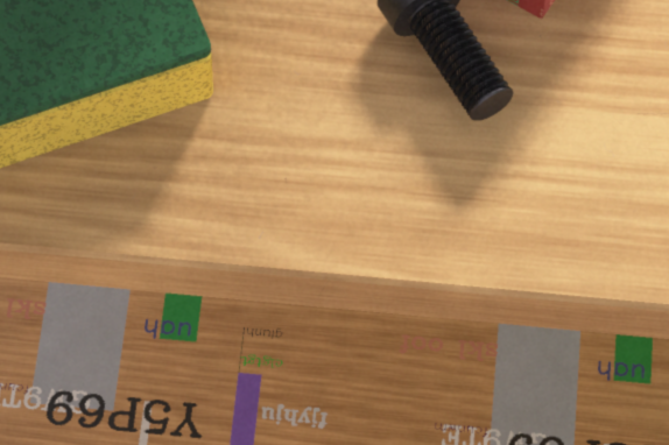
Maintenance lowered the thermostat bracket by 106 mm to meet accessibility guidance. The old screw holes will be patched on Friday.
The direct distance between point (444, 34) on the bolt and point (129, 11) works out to 120 mm.
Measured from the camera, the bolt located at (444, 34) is 1018 mm away.
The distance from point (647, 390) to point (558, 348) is 64 mm.
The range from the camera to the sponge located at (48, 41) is 995 mm.
